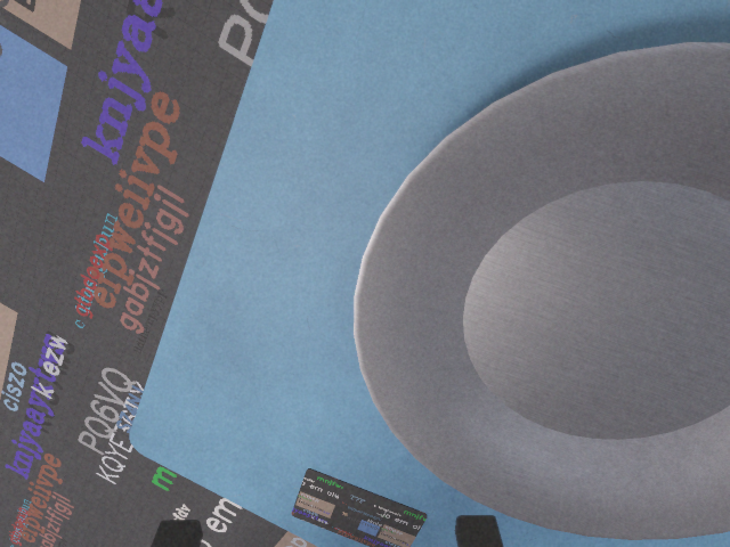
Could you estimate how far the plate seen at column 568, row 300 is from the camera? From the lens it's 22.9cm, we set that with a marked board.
Along the camera's viewing axis, the plate seen at column 568, row 300 is 22.9cm out.

